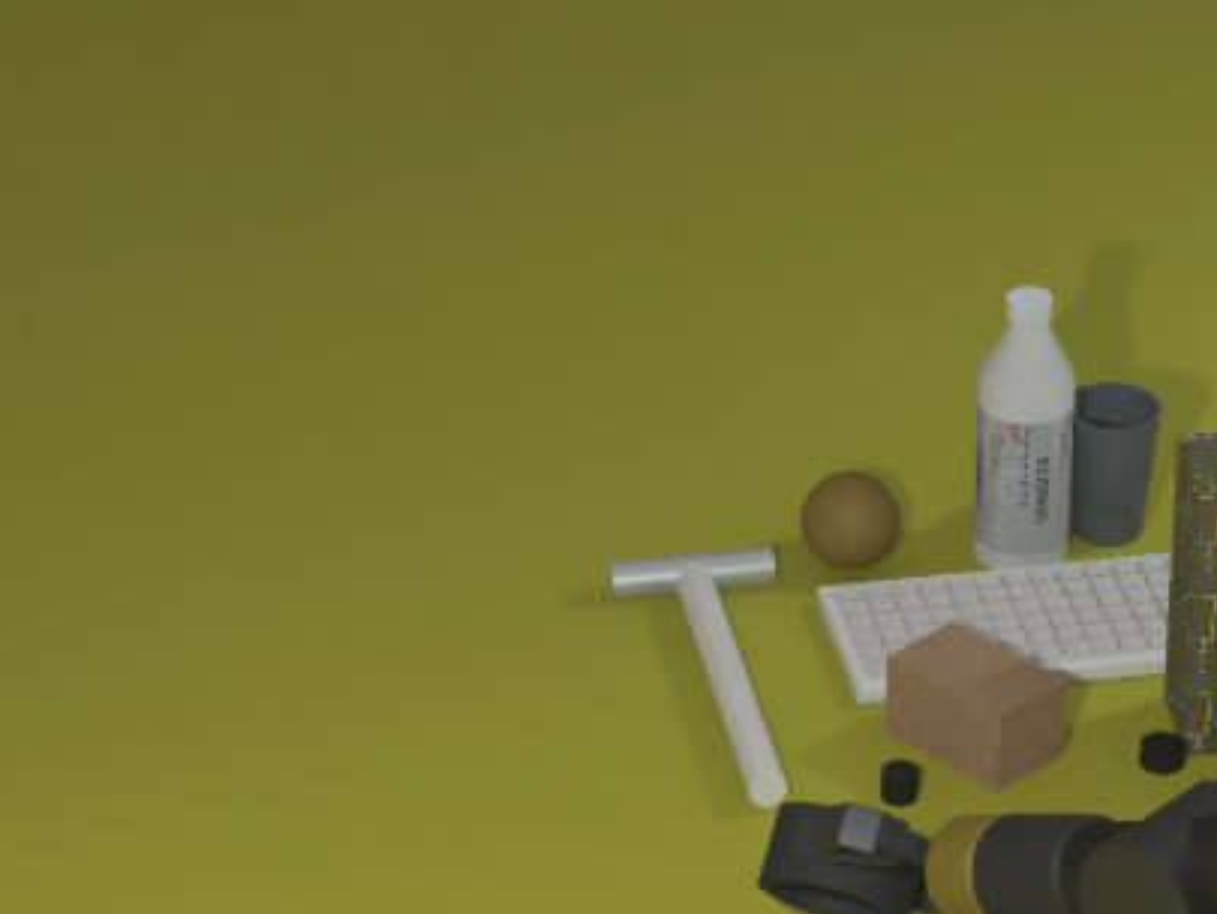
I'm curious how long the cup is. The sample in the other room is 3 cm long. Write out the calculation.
Distance ≈ 407.3 cm
Endpoints: (1112, 546), (1118, 384)
Size in the image = √((1118 − 1112)² + (546 − 384)²) = 162 px
Focal length ≈ 6000 px
Actual size = distance × size in the image / focal length = 407.3 × 162 / 6000 = 11.0 cm
